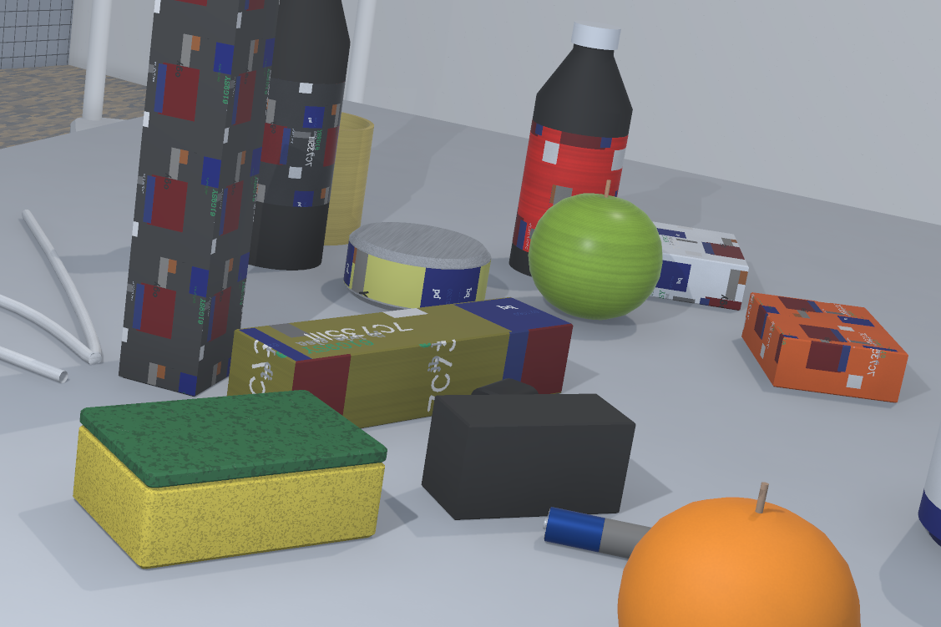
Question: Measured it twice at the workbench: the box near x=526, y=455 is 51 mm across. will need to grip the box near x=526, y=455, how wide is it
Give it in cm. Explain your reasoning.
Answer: Real size ≈ 5.1 cm (as stated)
Answer: 5.1 cm
